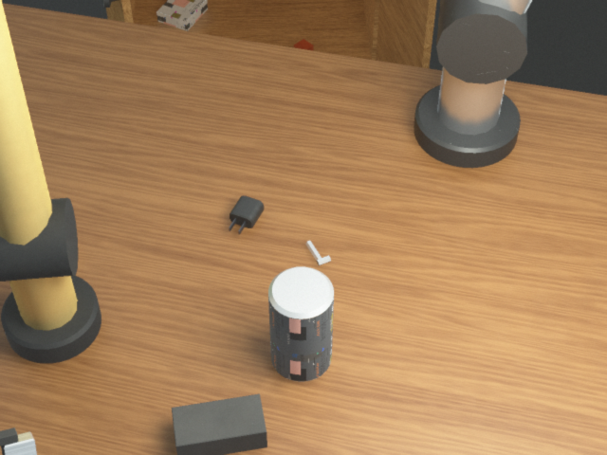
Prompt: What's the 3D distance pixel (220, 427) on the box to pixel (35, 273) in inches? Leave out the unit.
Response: 9.4

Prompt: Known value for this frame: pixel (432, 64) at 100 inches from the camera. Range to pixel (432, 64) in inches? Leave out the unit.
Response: 100

